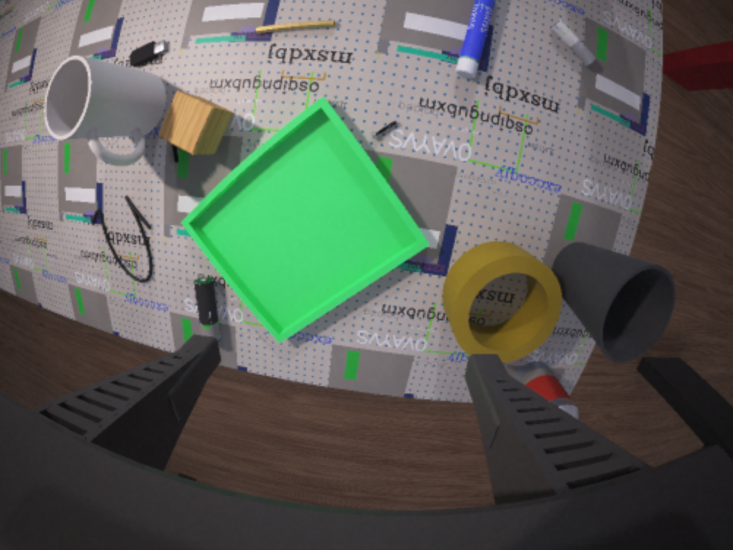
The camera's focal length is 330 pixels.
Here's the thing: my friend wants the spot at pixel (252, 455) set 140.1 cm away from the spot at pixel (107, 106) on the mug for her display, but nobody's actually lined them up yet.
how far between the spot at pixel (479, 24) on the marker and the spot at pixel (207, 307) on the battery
36.6 cm
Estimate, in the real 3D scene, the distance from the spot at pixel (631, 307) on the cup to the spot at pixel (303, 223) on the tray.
31.9 cm
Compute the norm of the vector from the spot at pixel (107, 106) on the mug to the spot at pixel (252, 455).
156.3 cm
